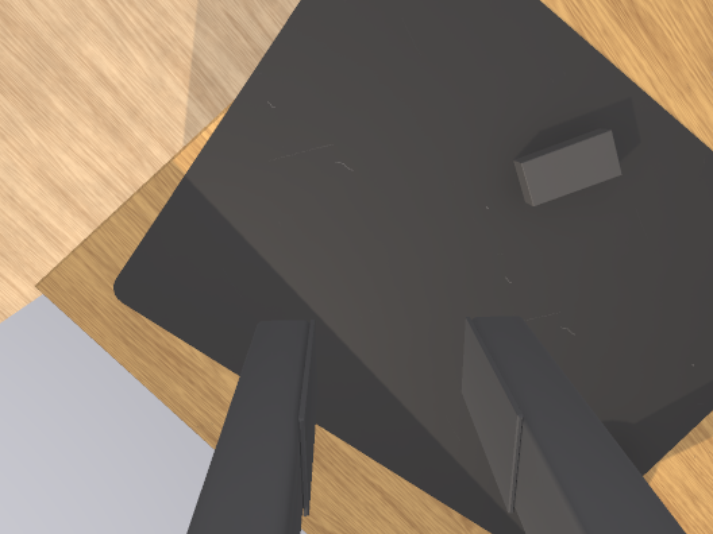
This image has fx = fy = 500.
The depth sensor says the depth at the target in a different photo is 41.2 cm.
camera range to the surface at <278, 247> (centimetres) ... 38.1
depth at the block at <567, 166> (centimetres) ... 35.3
